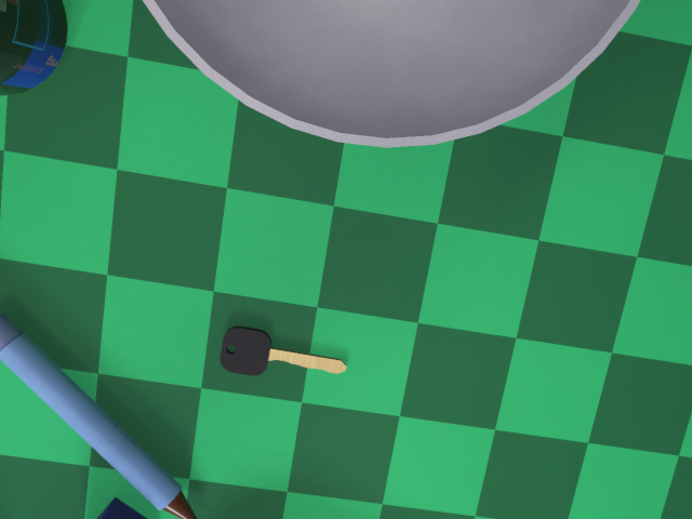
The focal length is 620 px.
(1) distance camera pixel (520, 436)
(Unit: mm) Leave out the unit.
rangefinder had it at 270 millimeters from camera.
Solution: 270
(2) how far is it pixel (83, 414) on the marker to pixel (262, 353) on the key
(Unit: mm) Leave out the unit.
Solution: 75
